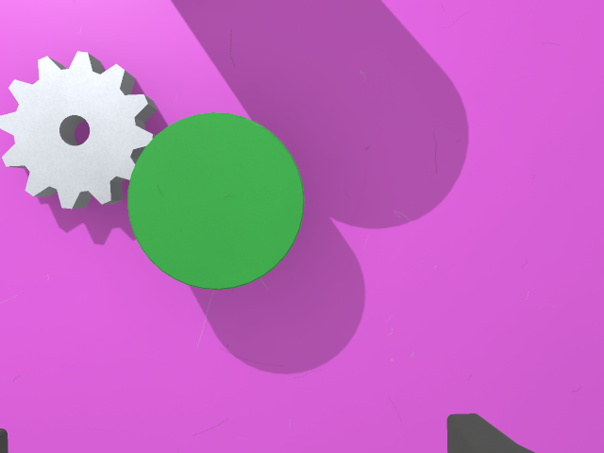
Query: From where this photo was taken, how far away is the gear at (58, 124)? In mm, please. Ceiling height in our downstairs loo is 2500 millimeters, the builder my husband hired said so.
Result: about 237 millimeters
